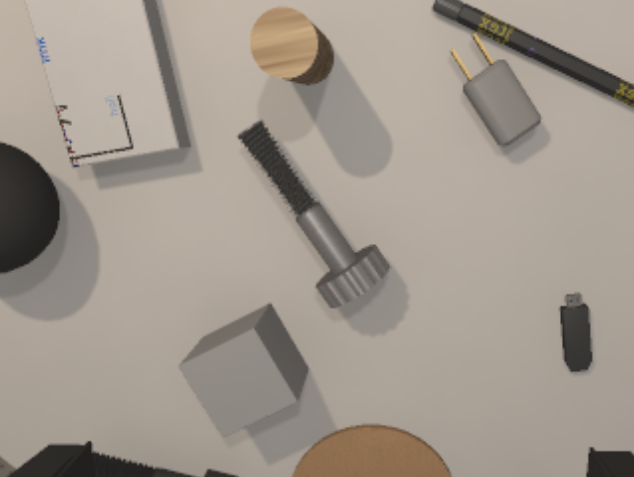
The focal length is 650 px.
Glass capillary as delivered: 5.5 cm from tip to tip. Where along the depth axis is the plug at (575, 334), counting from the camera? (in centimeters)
34.1 cm
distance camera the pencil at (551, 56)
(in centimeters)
31.4 cm
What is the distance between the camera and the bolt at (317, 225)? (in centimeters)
32.6 cm
